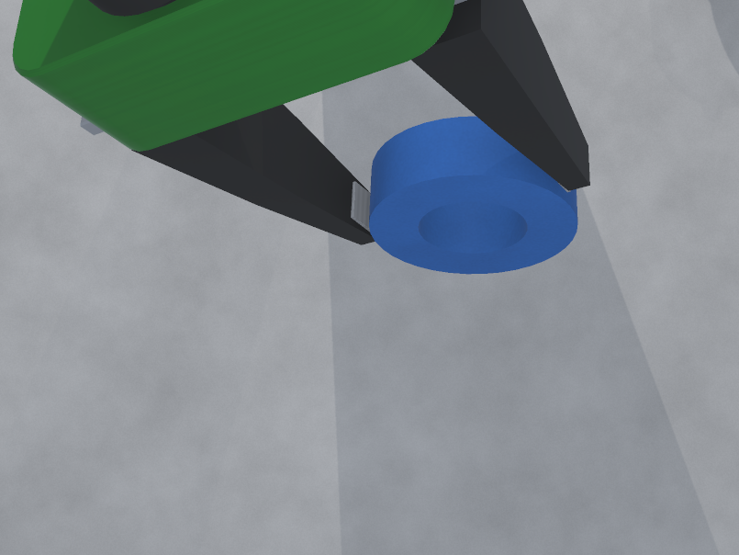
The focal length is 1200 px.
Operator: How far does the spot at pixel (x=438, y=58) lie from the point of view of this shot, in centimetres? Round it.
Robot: 27 cm
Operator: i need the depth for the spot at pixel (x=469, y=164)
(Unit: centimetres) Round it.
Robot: 33 cm
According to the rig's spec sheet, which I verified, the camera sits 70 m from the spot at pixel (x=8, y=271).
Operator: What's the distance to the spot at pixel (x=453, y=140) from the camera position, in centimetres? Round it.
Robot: 33 cm
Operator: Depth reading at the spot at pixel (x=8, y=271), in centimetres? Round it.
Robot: I think there's been a mix-up: it looks like 70 cm, not 70 m.
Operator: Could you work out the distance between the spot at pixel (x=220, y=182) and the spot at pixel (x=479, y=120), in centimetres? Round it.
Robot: 7 cm
